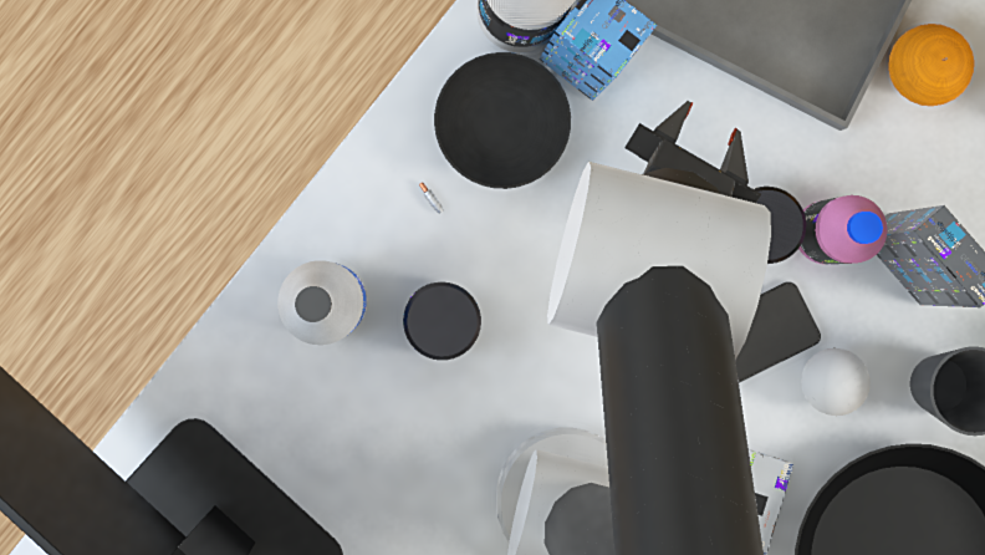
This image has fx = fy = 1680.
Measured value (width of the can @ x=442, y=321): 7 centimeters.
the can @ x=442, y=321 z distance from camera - 153 centimeters
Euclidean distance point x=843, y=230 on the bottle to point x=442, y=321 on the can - 37 centimeters
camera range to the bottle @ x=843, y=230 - 151 centimeters
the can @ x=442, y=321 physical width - 7 centimeters
